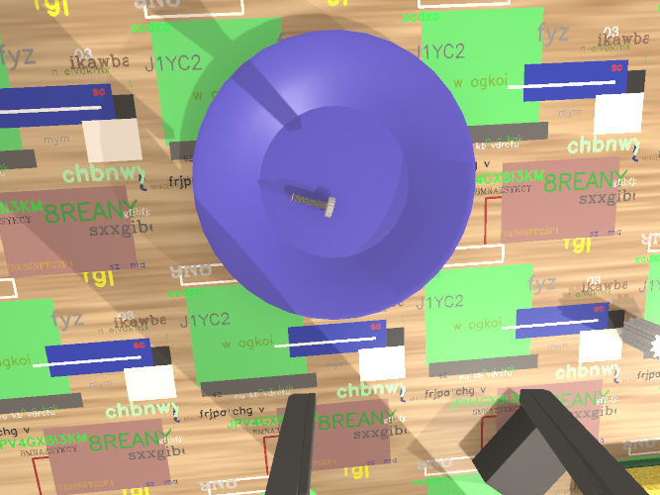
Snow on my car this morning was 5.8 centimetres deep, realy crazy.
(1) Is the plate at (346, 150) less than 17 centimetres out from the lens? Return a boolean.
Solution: false
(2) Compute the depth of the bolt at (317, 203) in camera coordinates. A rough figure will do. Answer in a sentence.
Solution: Its depth is about 22 centimetres.
